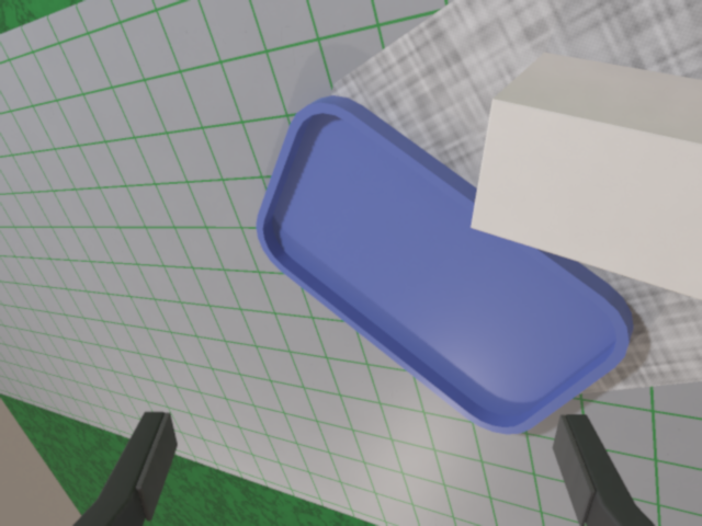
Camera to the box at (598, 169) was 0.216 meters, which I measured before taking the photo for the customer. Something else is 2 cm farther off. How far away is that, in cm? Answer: 23.6
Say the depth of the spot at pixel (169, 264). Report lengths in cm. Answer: 53.4
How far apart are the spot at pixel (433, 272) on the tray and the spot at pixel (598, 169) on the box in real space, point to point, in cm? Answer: 16.6
